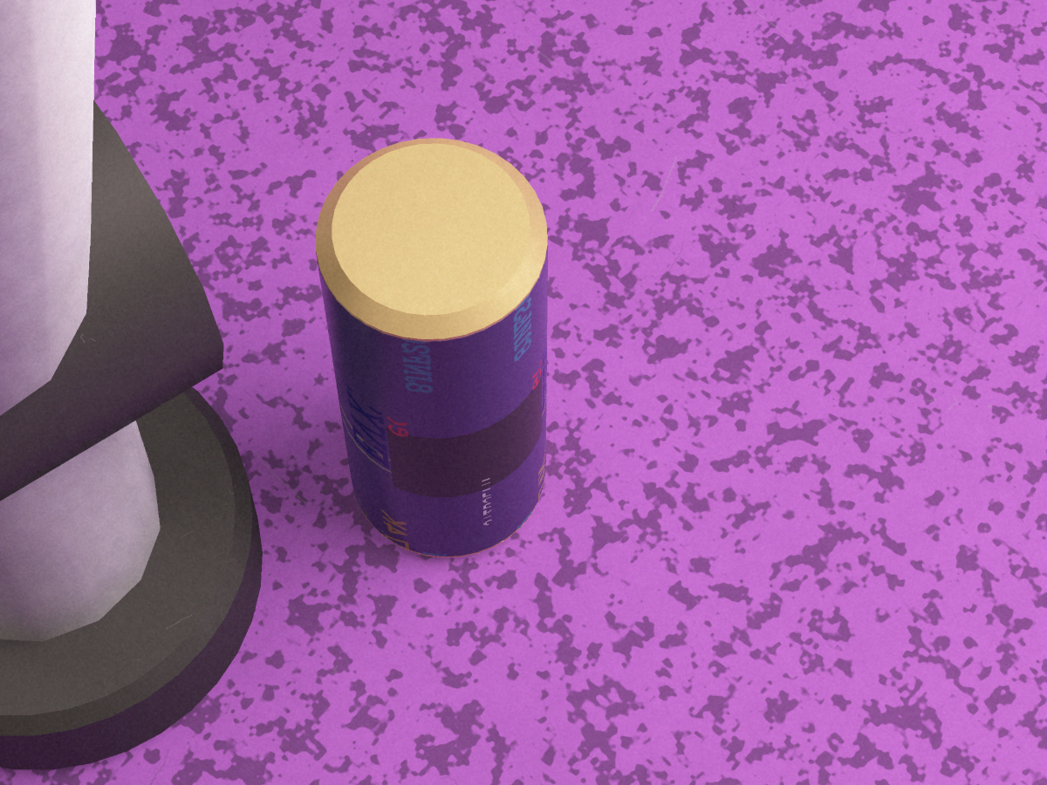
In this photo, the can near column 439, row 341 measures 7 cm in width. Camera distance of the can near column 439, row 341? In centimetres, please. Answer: ~76.7 cm
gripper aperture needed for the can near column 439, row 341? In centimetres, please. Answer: 7 cm
